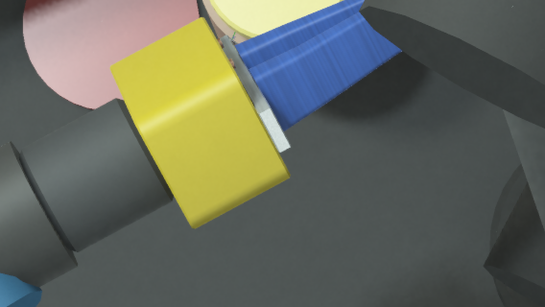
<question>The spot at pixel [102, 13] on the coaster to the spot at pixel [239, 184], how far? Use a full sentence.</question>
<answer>The spot at pixel [102, 13] on the coaster and the spot at pixel [239, 184] are 0.45m apart.</answer>
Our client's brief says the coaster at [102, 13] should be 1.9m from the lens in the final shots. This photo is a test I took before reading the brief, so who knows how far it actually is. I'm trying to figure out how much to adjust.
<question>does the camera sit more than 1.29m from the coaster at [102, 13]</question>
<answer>yes</answer>
